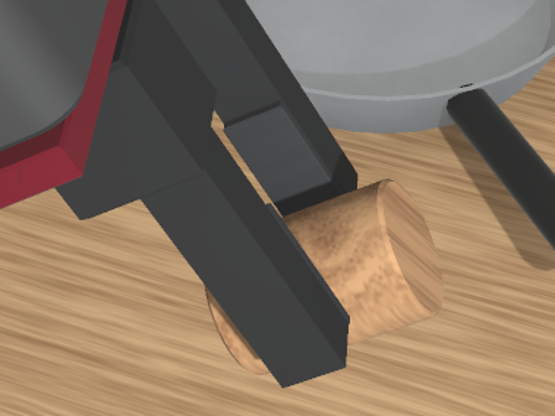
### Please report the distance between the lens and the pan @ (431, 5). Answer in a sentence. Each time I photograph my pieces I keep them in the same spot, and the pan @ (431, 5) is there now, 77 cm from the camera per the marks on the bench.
The scene depth at the pan @ (431, 5) is 77 cm.

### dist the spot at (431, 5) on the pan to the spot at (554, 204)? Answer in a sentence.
The Euclidean distance from the spot at (431, 5) on the pan to the spot at (554, 204) measures 17.8 cm.

